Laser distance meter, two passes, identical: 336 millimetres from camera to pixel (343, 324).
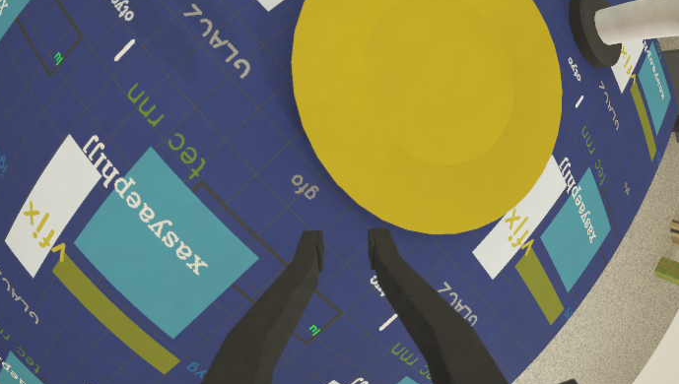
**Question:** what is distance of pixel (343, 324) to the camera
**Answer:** 336 millimetres from the camera.

